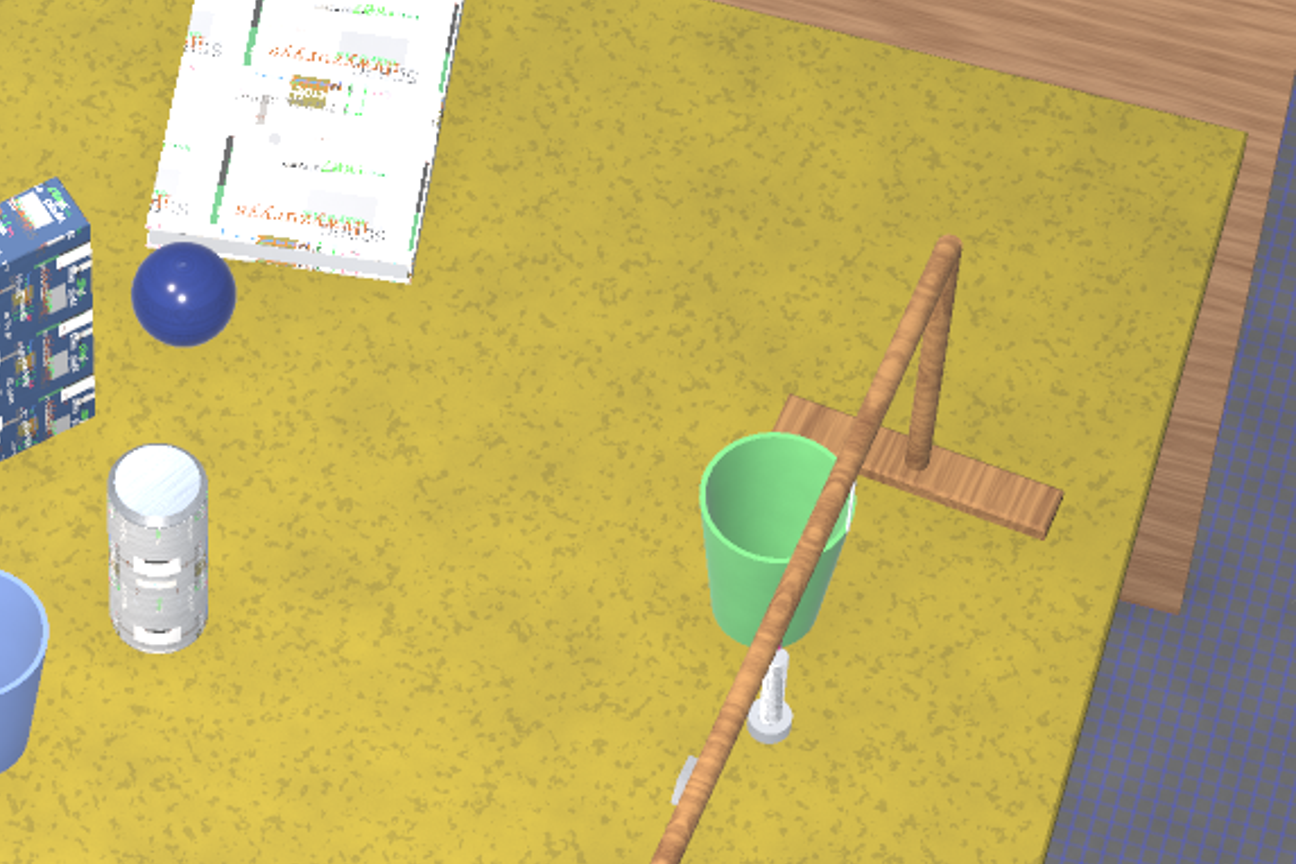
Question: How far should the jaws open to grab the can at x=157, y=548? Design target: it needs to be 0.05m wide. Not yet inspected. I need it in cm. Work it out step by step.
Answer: Depth ≈ 371.1 cm
Edges: (109, 548), (206, 548)
Size in pixels = 206 − 109 = 97 px
Focal length ≈ 7040 px
Actual size = depth × size in pixels / focal length = 371.1 × 97 / 7040 = 5.1 cm
